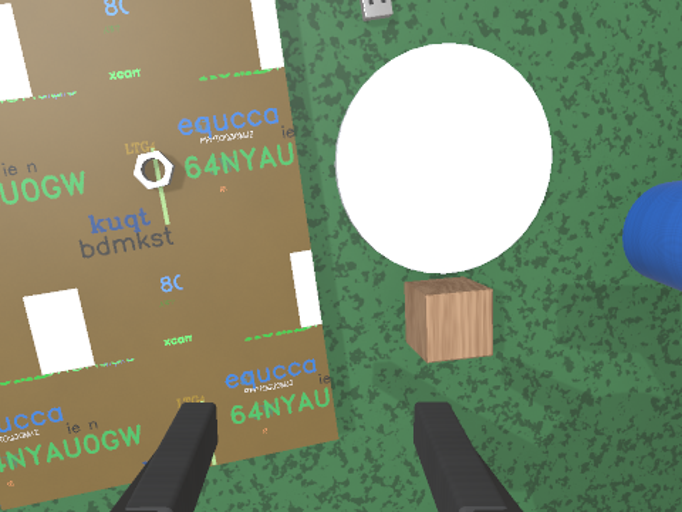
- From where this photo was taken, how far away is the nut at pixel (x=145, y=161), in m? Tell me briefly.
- Looks like 0.177 meters.
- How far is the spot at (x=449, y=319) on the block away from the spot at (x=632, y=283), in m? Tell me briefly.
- ~0.114 meters
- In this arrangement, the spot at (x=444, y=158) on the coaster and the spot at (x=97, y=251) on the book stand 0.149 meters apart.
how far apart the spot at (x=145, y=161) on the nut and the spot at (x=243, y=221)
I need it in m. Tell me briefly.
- Straight line: 0.042 meters.
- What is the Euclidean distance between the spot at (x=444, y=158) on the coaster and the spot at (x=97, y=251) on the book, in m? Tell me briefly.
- 0.149 meters, going by the figure you gave.
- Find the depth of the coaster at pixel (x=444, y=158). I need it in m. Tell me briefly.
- It's 0.214 meters away.
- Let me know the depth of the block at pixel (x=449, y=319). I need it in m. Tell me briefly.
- 0.198 meters from the camera.
